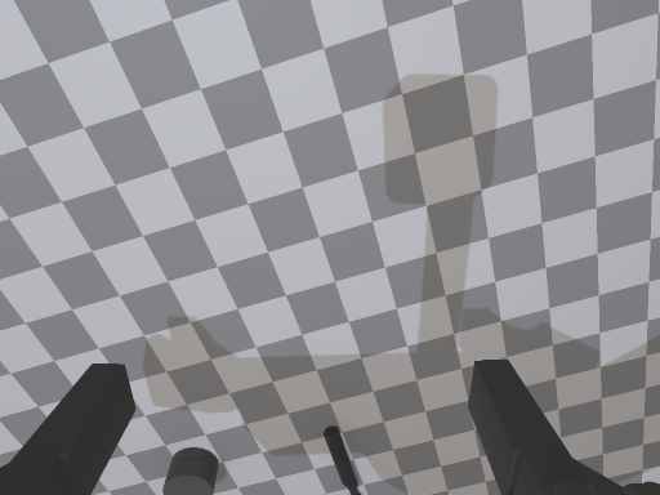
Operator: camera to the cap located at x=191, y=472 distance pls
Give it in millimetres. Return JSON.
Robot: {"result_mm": 192}
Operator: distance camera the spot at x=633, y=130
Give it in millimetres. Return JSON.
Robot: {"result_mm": 147}
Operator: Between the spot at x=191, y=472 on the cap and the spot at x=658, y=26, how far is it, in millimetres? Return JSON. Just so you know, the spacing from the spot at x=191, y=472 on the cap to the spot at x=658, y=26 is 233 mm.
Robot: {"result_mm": 233}
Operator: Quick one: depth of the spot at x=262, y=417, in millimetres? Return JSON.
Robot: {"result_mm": 197}
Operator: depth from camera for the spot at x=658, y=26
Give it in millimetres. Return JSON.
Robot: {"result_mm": 133}
